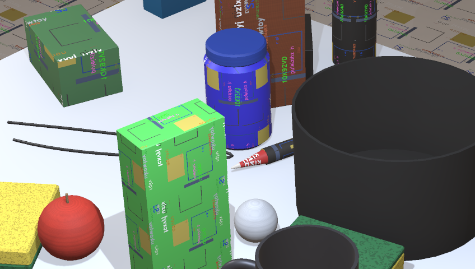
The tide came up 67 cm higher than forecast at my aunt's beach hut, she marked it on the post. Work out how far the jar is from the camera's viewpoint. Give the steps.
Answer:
Physical span ~ 6.9 cm
Endpoints: (205, 90), (270, 88)
Apparent span = sqrt((270 - 205)**2 + (90 - 88)**2) = 65 px
Focal length ~ 1250 px
Distance from the camera = focal length * physical span / apparent span = 1250 * 6.9 / 65 = 132.7 cm
